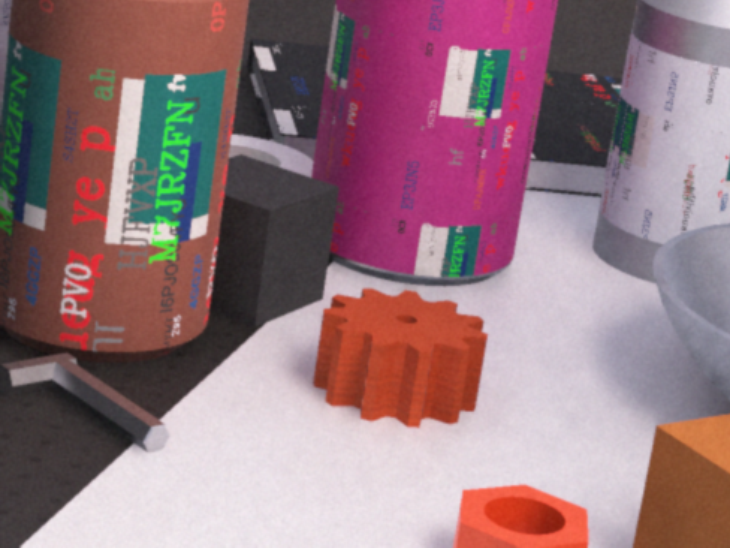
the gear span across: 4.8 cm
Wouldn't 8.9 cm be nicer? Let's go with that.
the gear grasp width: 4.8 cm
